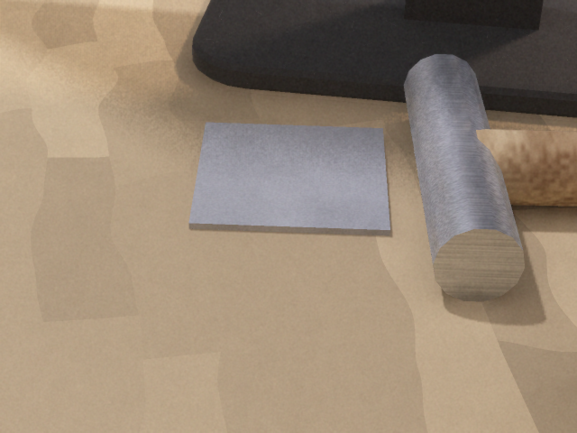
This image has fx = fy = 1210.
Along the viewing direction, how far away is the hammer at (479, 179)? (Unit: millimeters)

About 369 millimeters

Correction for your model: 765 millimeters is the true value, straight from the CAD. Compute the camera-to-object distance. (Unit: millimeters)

765 millimeters

